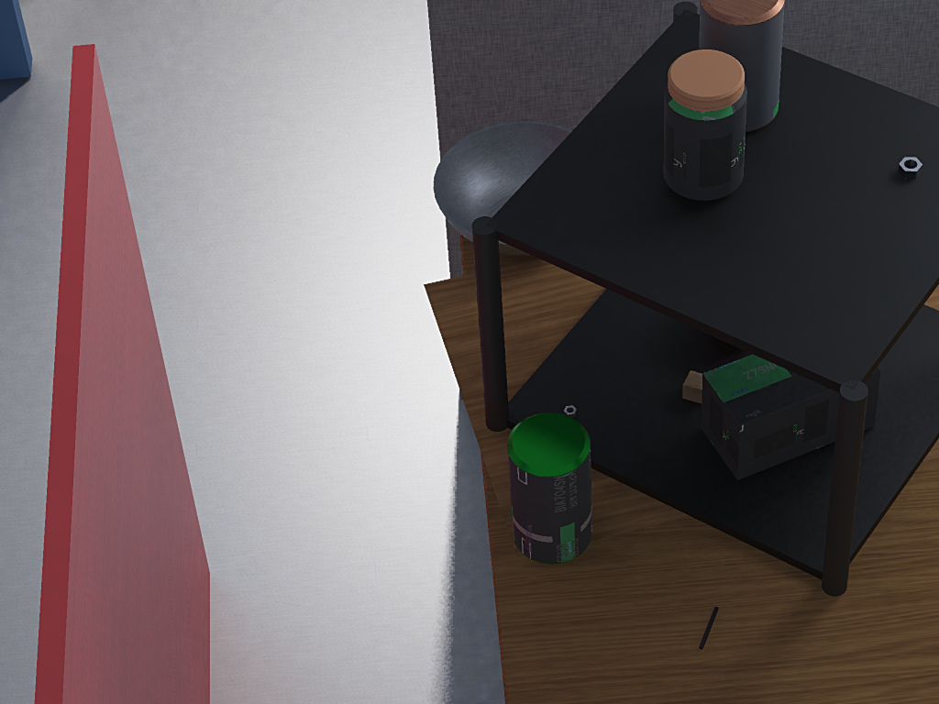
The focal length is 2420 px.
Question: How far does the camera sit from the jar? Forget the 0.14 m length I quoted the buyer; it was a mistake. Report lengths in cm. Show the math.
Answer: Physical size ≈ 12.0 cm
Endpoints: (705, 49), (705, 200)
Apparent size = 200 - 49 = 151 px
Depth = focal length · physical size / apparent size = 2420 · 12.0 / 151 = 192.3 cm
